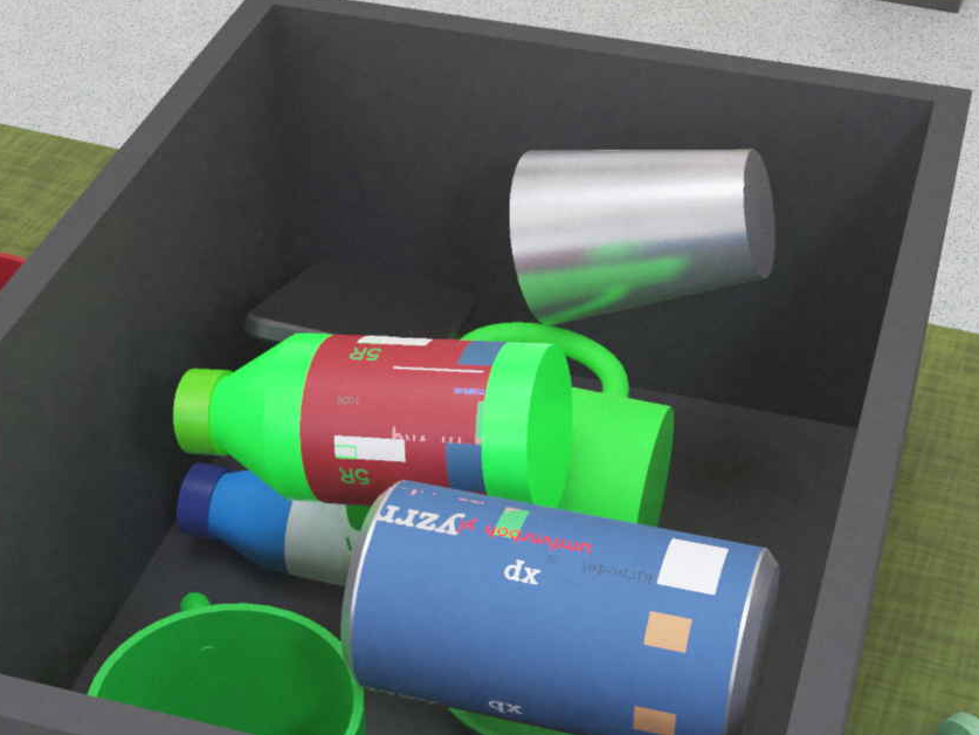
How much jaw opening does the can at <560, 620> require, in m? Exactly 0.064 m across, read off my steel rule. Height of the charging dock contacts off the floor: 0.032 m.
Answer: 0.064
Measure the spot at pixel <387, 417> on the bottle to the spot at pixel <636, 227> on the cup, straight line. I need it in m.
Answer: 0.138
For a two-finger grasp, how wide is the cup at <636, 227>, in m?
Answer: 0.058
